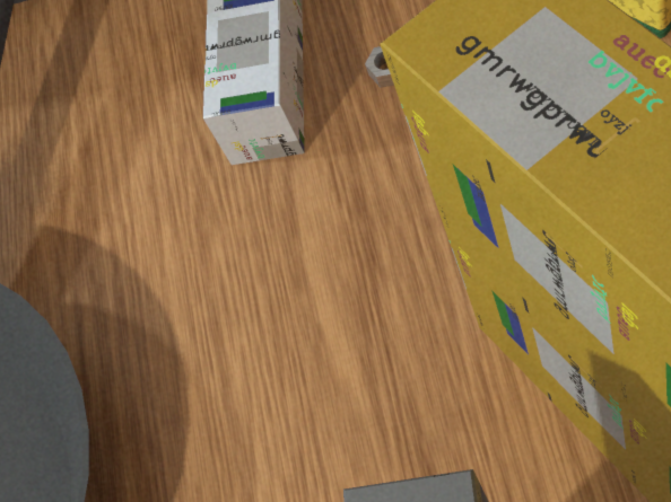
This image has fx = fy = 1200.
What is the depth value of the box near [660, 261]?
31.2 centimetres
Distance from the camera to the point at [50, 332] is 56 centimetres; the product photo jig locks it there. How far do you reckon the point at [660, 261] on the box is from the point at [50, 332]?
33 centimetres
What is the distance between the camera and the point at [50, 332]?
56 centimetres
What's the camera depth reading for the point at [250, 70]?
60.3 centimetres
